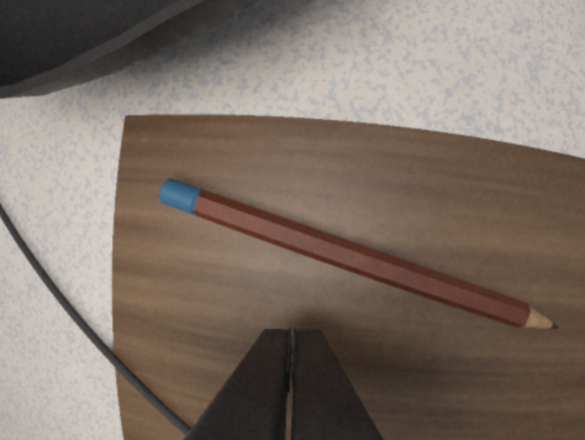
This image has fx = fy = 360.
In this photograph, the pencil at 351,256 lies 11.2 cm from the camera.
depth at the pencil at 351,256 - 11.2 cm
